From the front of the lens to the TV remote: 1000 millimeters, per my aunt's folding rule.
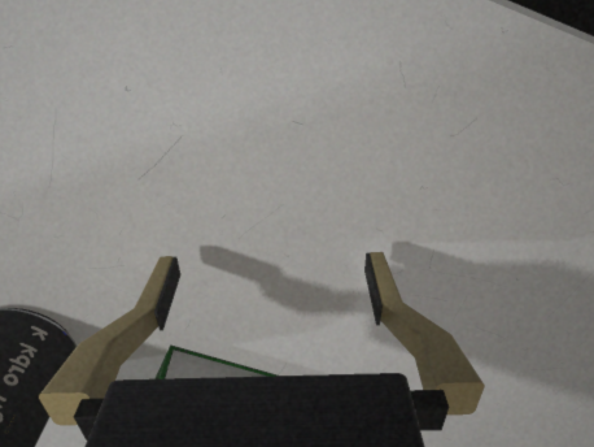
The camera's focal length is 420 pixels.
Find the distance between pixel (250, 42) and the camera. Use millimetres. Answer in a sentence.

The camera is 135 millimeters from pixel (250, 42).

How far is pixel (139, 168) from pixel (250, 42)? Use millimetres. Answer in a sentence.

I get 65 millimeters.

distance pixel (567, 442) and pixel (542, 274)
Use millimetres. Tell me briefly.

Roughly 157 millimeters in a straight line.

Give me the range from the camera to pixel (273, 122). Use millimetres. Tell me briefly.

Around 151 millimeters.

